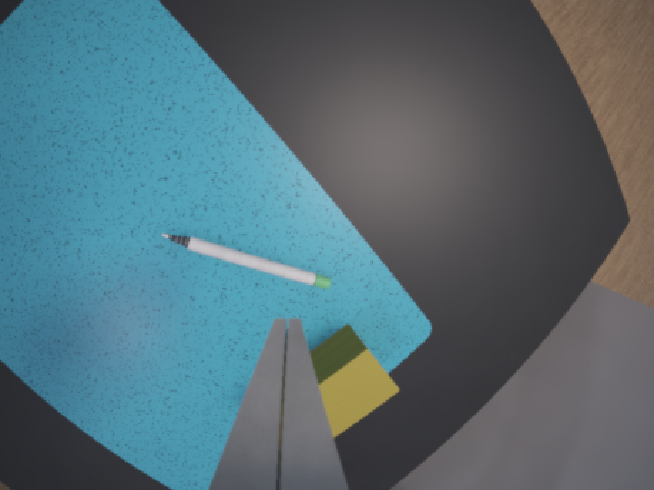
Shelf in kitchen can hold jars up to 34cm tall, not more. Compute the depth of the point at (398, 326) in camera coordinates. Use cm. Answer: Approx. 31cm
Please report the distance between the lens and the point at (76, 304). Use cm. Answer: Approx. 24cm
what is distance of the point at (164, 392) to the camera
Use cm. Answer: Approx. 27cm
